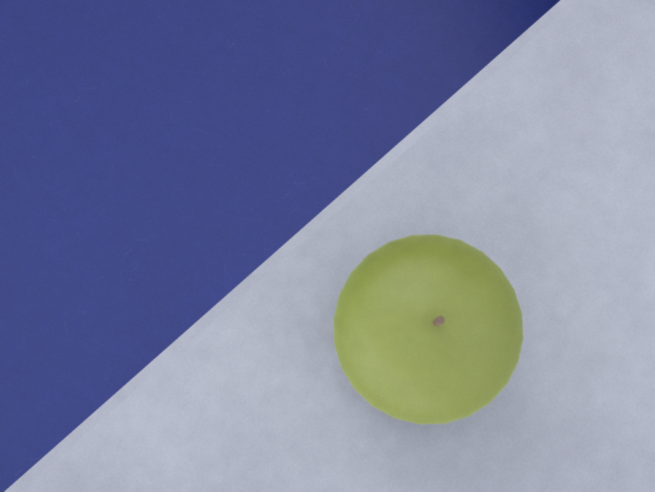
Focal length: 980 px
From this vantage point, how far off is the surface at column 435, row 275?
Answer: The camera is 306 mm from the surface at column 435, row 275.
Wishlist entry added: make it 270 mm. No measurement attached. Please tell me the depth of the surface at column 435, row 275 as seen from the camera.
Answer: The depth is 306 mm.
